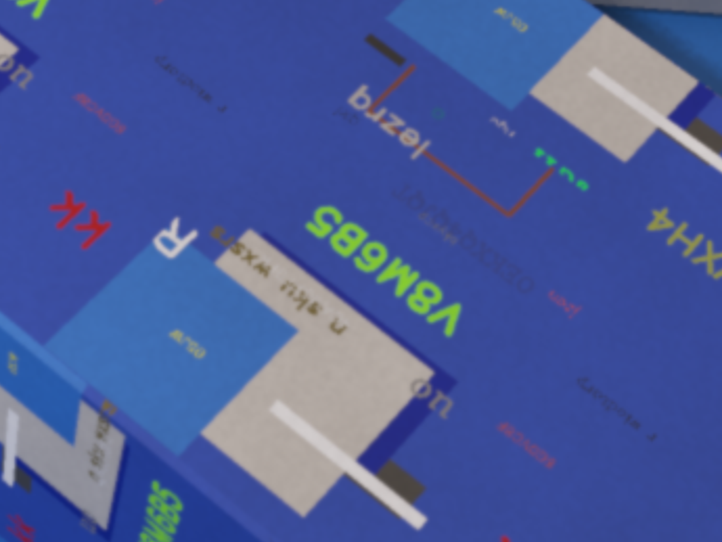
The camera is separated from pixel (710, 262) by 20.1 centimetres.
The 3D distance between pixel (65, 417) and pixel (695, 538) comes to 6 centimetres.
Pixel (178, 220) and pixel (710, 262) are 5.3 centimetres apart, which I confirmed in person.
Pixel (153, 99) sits 19.7 centimetres from the camera.
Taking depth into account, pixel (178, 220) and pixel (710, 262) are 5.3 centimetres apart.
